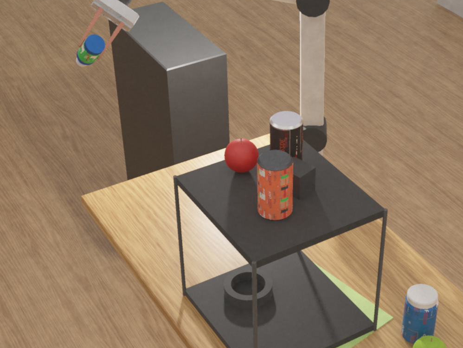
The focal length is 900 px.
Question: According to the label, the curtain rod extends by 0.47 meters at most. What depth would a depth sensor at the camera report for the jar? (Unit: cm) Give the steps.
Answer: True size ≈ 6.6 cm
Edges: (404, 312), (436, 316)
Apparent size = √((436 − 404)² + (316 − 312)²) = 32 px
Depth = focal length × true size ÷ apparent size = 900 × 6.6 ÷ 32 = 185.6 cm
